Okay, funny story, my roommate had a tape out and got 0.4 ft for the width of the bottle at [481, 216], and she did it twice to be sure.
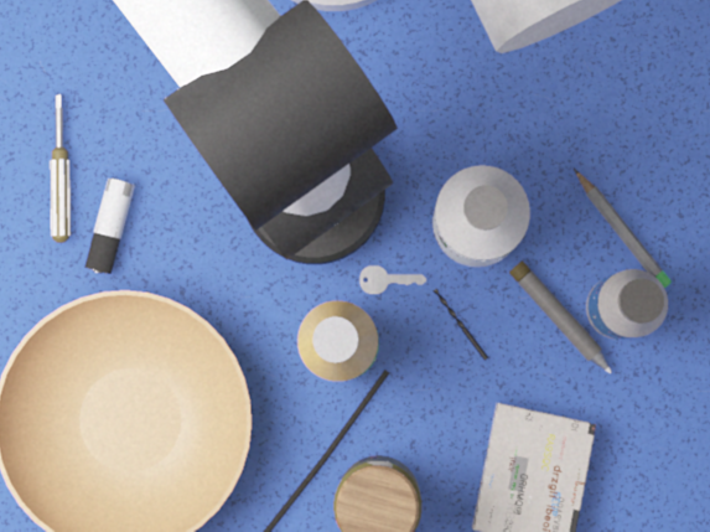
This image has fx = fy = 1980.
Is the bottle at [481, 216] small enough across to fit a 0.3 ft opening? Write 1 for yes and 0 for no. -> 0
